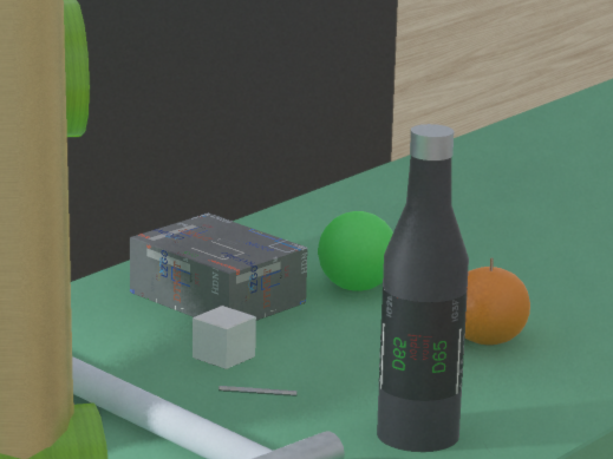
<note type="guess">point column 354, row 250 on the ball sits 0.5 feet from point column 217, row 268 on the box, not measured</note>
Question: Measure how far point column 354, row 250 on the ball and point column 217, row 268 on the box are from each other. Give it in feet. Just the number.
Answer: 0.4

